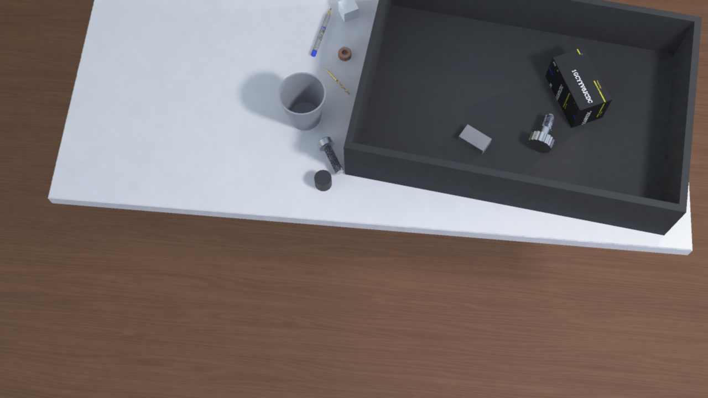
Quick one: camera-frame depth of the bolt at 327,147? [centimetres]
167 cm
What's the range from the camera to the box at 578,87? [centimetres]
165 cm
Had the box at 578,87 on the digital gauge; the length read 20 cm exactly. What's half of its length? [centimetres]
10 cm
